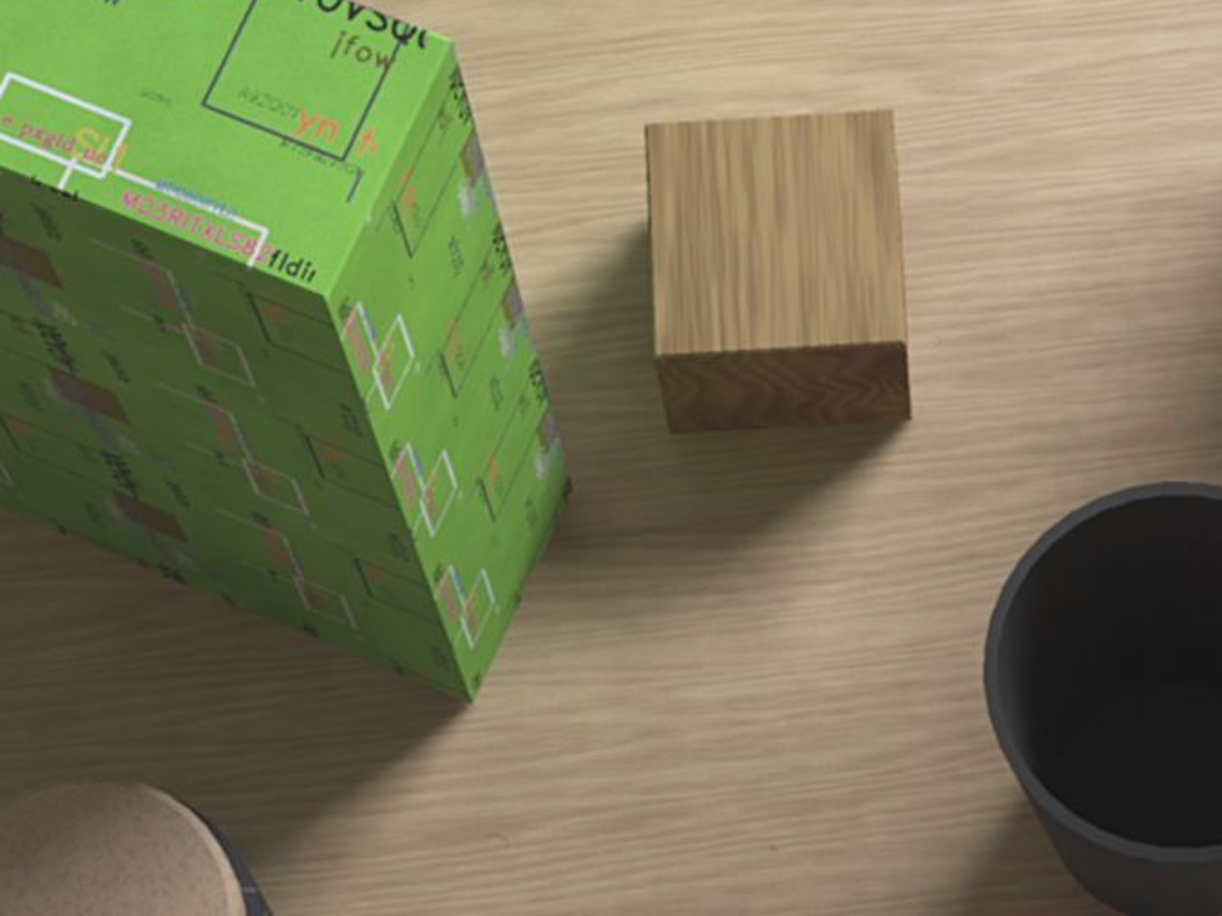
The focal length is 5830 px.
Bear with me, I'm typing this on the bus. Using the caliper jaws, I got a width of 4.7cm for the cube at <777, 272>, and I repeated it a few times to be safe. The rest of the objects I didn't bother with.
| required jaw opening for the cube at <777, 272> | 4.7cm. |
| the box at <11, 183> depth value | 90.8cm. |
